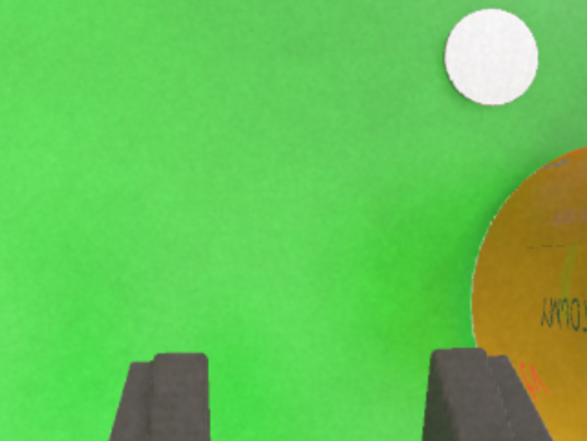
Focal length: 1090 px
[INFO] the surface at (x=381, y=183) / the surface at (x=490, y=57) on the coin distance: 34 millimeters
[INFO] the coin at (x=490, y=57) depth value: 230 millimeters
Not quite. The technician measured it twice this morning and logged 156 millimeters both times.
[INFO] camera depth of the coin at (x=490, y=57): 156 millimeters
